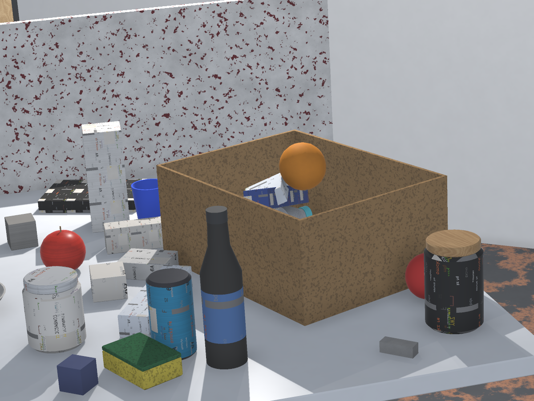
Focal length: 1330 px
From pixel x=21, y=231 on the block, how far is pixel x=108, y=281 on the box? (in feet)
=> 1.1 feet.
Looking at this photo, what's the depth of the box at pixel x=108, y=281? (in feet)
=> 7 feet.
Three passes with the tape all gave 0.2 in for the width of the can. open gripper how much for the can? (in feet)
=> That 0.2 in doesn't fit this picture. I'd estimate 0.2 feet.
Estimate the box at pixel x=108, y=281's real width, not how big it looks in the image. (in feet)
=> 0.2 feet.
